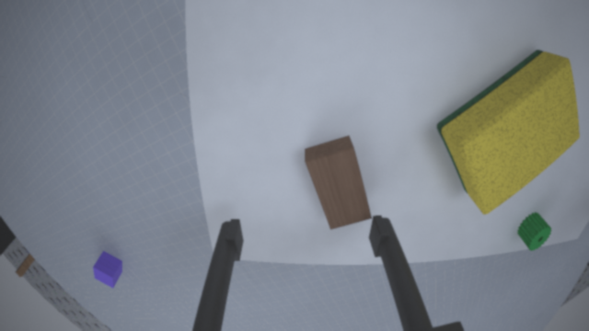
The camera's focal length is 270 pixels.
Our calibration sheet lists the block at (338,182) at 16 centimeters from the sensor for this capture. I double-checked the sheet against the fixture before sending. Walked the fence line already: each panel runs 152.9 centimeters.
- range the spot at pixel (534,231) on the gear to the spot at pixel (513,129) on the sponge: 14.8 centimeters
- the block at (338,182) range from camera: 16 centimeters
